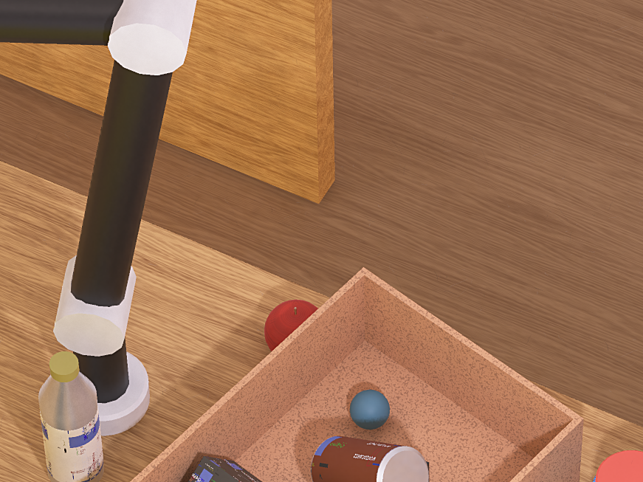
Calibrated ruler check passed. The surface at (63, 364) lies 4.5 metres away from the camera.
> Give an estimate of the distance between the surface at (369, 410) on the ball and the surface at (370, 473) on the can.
0.2 metres
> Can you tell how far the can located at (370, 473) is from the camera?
4.5 metres
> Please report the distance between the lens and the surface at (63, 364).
4.5 metres
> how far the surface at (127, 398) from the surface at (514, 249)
1.6 metres
